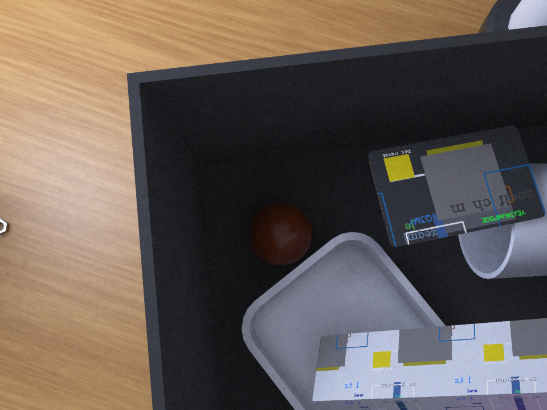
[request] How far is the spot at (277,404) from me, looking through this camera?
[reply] roughly 42.2cm
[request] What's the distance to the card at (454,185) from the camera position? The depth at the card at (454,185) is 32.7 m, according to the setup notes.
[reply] I think there's been a mix-up: it looks like 32.7cm, not 32.7 m.
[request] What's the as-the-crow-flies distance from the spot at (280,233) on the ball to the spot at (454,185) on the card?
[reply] roughly 12.1cm
